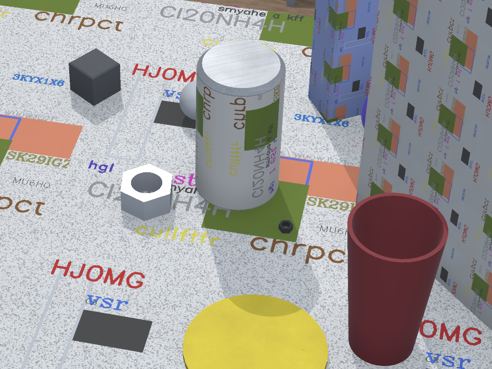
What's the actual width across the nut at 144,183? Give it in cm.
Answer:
4 cm
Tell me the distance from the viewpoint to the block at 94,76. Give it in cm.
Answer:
118.8 cm
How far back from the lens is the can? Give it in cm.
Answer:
104.7 cm
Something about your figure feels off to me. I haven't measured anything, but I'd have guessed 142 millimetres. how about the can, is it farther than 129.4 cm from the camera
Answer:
no
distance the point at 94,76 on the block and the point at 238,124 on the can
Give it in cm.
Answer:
18.7 cm
